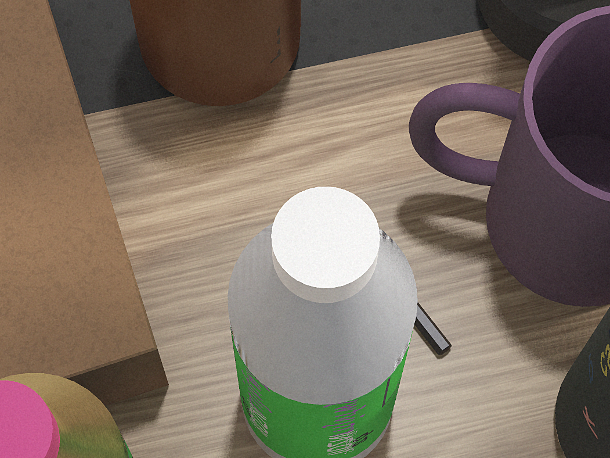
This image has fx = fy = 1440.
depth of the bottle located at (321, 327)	416 millimeters
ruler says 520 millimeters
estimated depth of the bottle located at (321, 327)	520 millimeters
